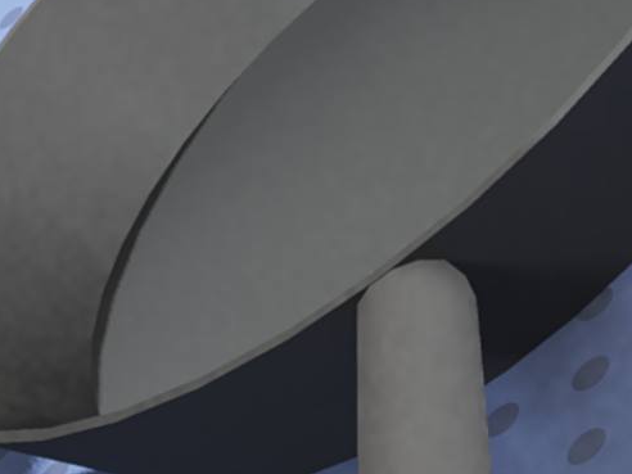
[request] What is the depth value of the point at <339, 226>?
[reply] About 76.1cm
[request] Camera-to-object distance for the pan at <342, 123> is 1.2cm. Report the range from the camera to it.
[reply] About 79.5cm, going by the photo. Is 1.2cm a typo?
